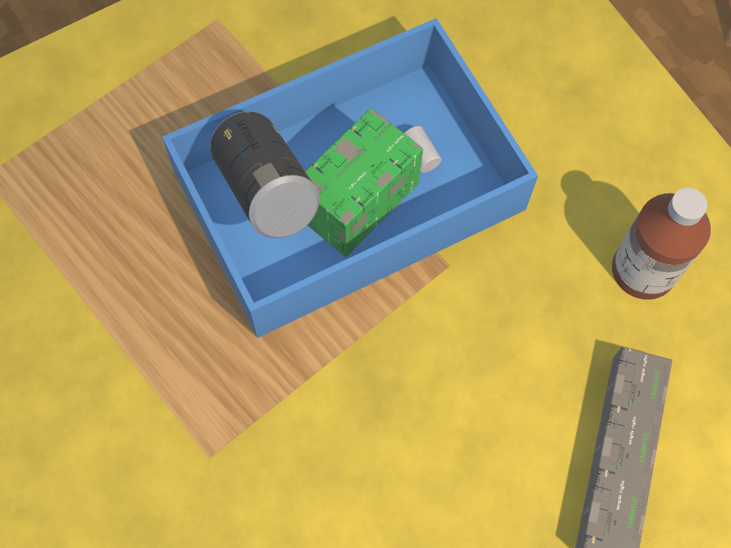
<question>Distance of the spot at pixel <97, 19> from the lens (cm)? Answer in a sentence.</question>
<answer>The spot at pixel <97, 19> is at a depth of 114.2 cm.</answer>
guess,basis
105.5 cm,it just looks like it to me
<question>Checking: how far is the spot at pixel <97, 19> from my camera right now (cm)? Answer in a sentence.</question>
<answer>The distance from the camera to the spot at pixel <97, 19> is 114.2 cm.</answer>
